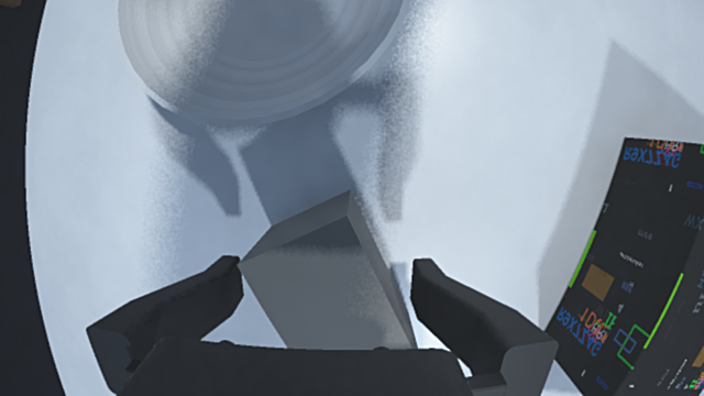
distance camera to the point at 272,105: 147 millimeters
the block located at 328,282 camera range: 127 millimeters
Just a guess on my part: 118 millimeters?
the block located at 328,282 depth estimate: 127 millimeters
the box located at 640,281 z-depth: 129 millimeters
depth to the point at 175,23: 153 millimeters
